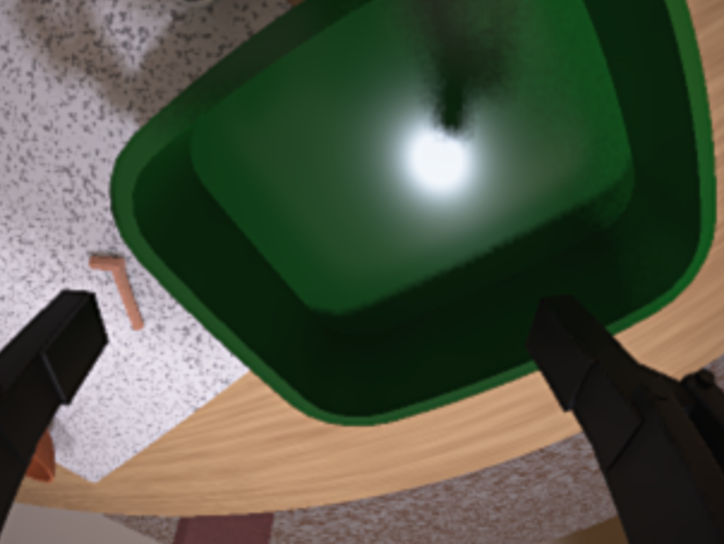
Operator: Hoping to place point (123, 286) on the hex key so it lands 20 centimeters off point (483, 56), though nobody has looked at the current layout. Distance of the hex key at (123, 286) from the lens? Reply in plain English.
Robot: The camera is 17.1 centimeters from the hex key at (123, 286).
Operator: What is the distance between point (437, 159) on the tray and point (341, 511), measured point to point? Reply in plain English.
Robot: 274.8 centimeters or so.
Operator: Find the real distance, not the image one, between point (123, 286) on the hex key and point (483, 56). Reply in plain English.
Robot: Looks like 18.2 centimeters.
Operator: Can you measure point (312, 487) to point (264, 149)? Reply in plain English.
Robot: Straight line: 29.5 centimeters.
